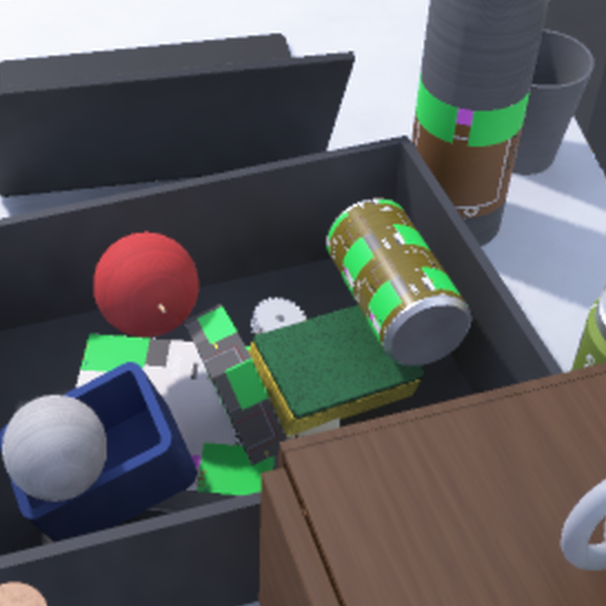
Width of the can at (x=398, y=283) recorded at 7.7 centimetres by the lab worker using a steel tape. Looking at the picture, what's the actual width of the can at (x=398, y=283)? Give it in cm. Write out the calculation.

True size ≈ 7.7 cm (your figure)
So the width is 7.7 cm.
